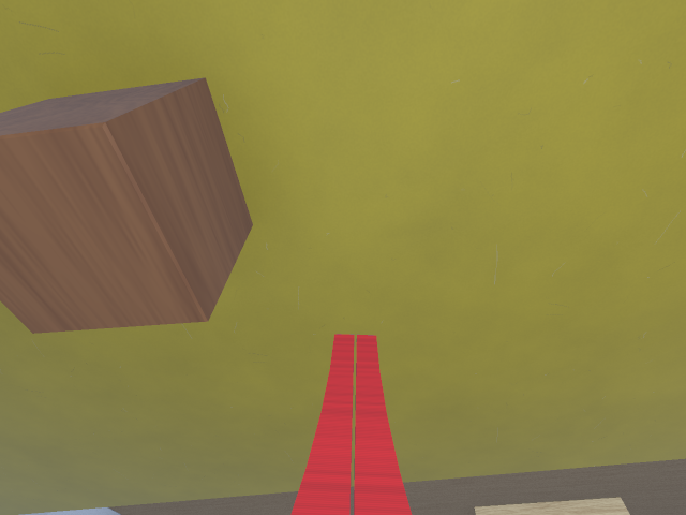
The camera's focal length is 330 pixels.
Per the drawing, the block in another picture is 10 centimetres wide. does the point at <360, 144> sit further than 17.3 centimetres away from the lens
no
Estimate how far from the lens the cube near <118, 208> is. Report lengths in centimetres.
7.6 centimetres
